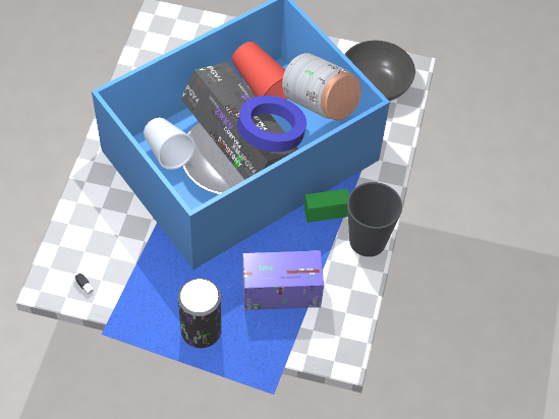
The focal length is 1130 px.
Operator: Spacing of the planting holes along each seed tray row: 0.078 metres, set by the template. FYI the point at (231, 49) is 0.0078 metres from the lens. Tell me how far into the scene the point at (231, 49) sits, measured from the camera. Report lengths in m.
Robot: I think there's been a mix-up: it looks like 2.04 metres, not 0.0078 metres.
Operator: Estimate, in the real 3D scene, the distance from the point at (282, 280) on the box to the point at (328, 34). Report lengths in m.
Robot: 1.57 metres.
